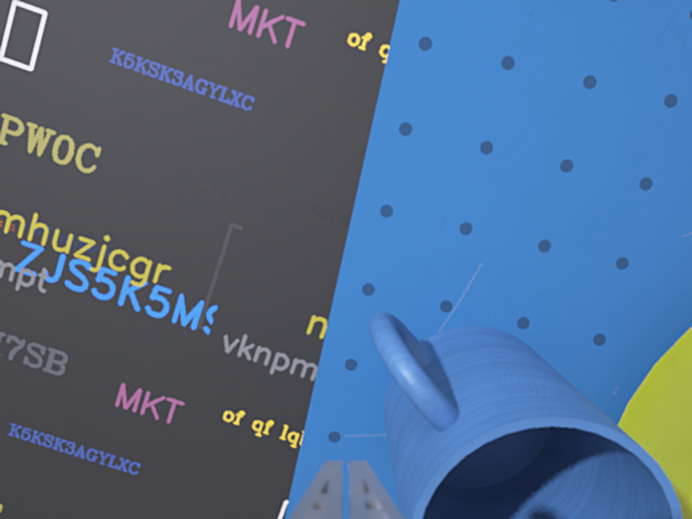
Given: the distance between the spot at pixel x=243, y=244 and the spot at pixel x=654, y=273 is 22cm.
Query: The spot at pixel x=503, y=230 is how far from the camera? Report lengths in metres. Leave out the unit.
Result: 0.287
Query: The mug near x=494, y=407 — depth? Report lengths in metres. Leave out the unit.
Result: 0.195
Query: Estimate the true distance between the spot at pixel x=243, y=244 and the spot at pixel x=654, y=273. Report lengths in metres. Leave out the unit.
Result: 0.22
